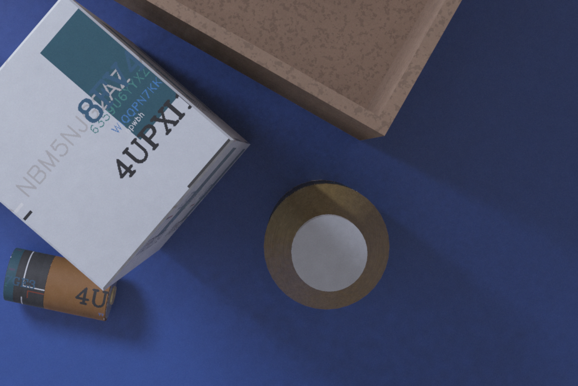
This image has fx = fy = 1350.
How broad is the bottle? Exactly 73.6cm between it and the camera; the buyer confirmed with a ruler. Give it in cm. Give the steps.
Depth = 73.6 cm (given)
Endpoints: (269, 219), (383, 272)
Apparent span = √((383 - 269)² + (272 - 219)²) = 126 px
Actual span = depth · apparent span / focal length = 73.6 · 126 / 1350 = 6.9 cm
